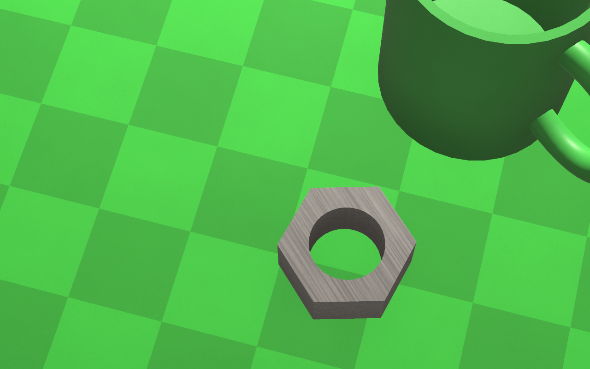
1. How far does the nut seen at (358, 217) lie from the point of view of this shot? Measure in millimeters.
~390 mm
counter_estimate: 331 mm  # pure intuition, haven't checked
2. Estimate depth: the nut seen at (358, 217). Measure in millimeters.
~390 mm
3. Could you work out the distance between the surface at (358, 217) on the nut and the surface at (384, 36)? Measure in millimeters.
~60 mm
